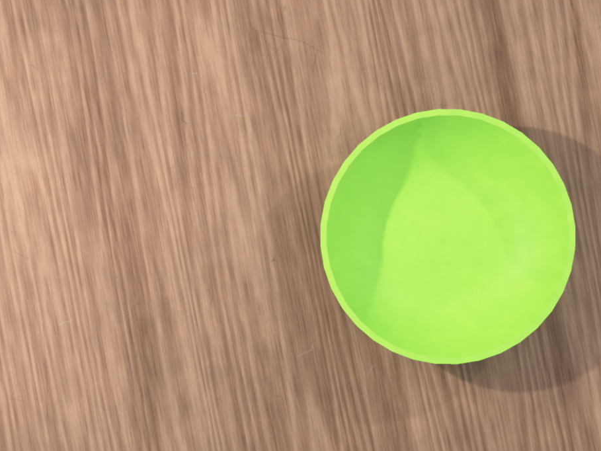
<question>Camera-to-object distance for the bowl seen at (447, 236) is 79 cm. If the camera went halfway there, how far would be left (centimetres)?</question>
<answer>Going by the figure you gave, it's 39.5 centimetres.</answer>
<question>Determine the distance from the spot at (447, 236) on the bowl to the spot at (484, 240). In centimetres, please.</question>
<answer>1.9 centimetres</answer>
